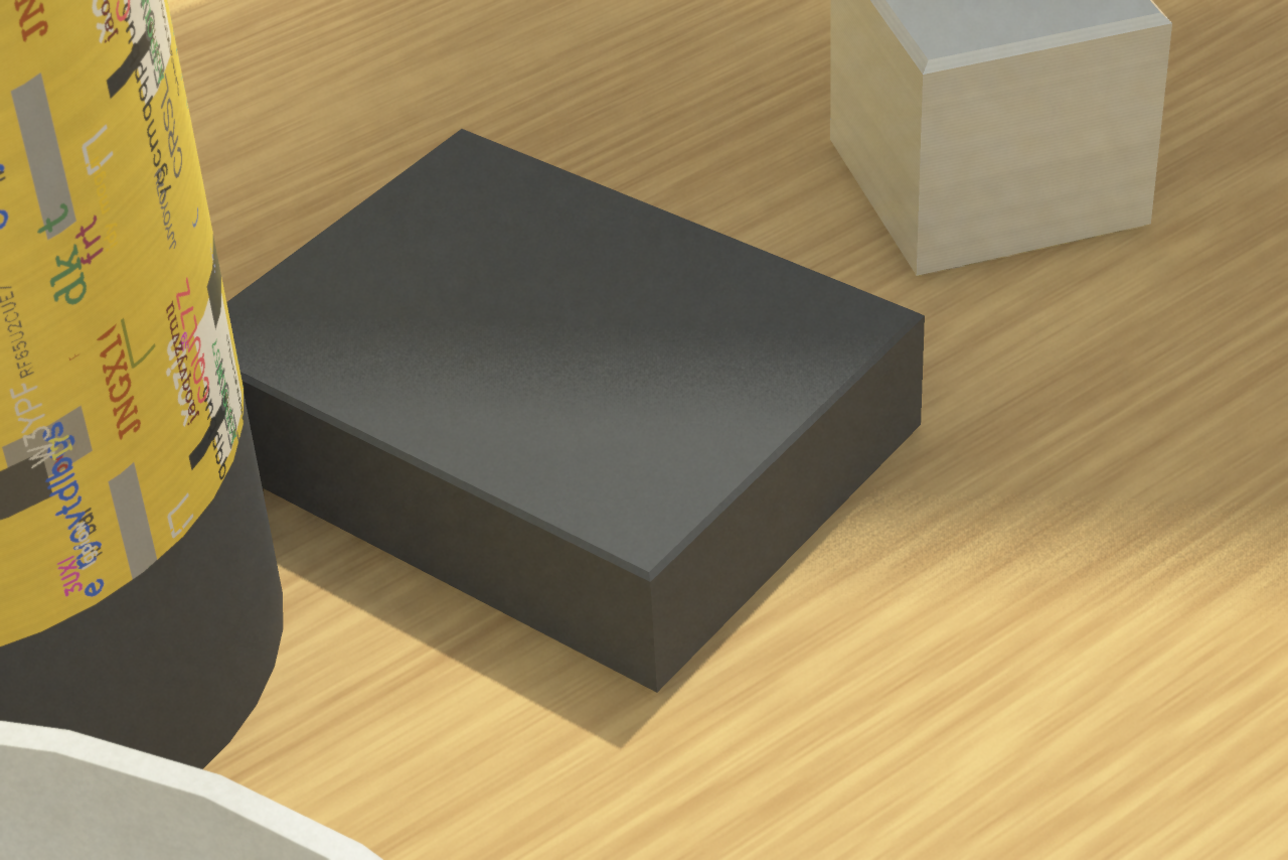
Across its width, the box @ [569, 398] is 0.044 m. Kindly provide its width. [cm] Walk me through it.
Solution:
Physical size = 4.4 cm, as given
So the width is 4.4 cm.
